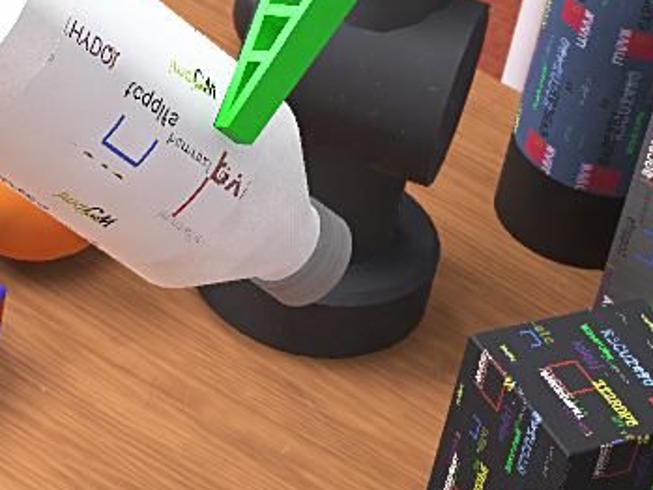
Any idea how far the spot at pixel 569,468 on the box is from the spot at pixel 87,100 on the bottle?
33 cm.
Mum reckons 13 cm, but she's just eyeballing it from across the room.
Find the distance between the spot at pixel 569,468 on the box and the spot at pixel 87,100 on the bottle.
33 cm.
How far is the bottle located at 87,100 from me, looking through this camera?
83 cm.
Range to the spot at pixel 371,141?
126 cm.
